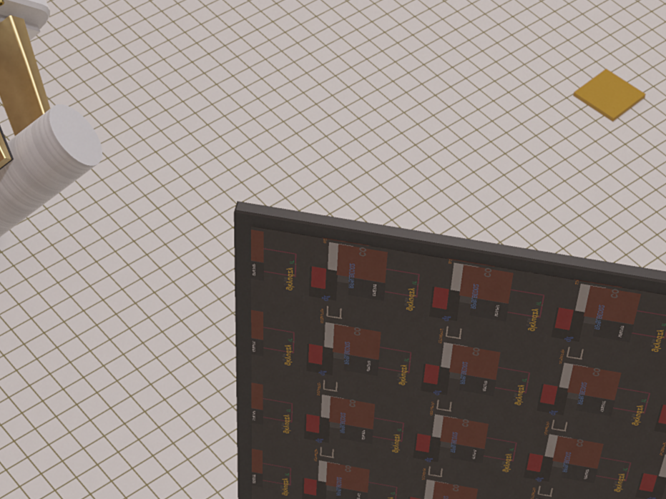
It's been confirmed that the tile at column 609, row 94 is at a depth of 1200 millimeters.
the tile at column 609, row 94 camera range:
1200 millimeters.
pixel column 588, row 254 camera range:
1107 millimeters.
